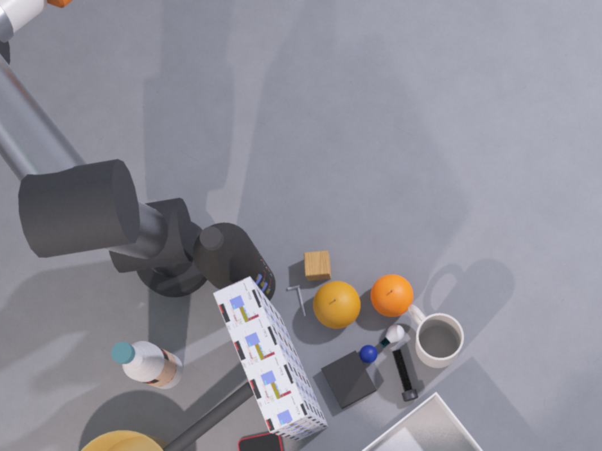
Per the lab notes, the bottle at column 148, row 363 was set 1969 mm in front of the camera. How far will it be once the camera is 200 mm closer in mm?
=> 1769
